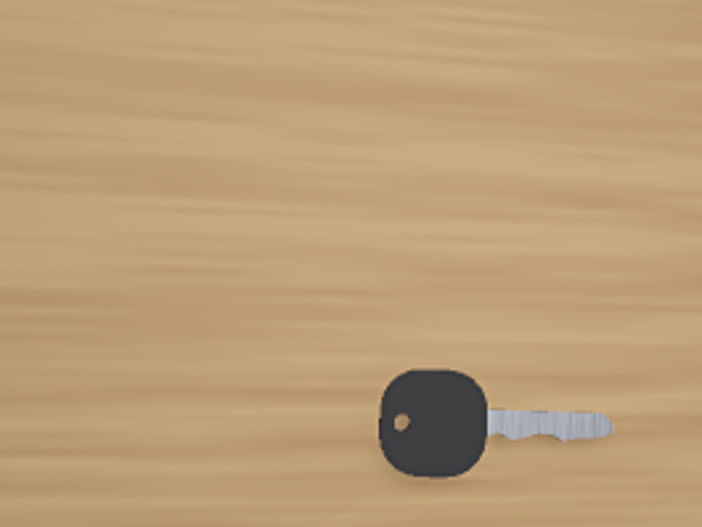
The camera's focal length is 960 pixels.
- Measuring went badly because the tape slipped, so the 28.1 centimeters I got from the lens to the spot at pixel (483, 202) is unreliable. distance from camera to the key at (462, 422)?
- around 22.3 centimeters
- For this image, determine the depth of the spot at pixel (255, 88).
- around 23 centimeters
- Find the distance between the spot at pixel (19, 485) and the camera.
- around 21.8 centimeters
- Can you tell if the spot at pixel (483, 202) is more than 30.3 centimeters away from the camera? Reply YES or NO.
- NO
